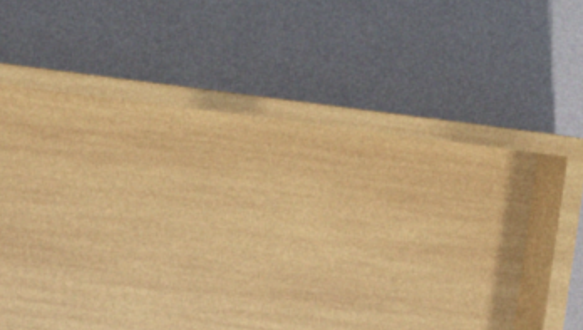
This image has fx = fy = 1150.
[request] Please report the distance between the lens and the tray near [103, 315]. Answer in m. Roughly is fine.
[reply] ~0.22 metres
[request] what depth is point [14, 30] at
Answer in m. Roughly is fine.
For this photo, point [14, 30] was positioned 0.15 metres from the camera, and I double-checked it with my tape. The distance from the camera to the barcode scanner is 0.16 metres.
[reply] 0.15 metres
